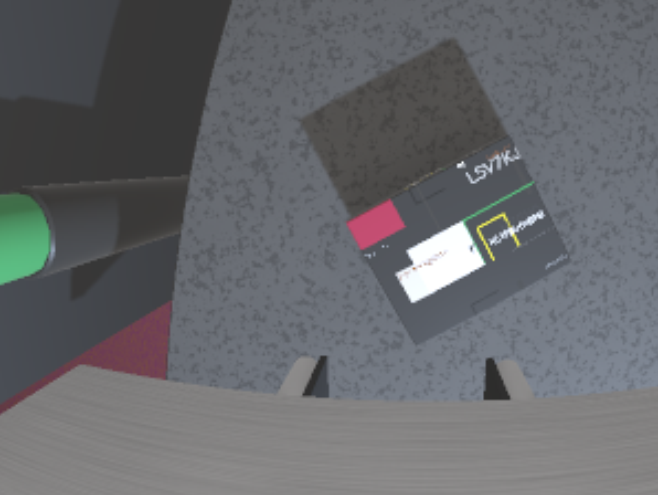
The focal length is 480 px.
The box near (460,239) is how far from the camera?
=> About 31.7 cm.
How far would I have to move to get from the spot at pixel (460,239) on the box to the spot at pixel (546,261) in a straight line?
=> About 6.4 cm.
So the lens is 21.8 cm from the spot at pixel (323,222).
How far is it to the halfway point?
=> 10.9 cm.
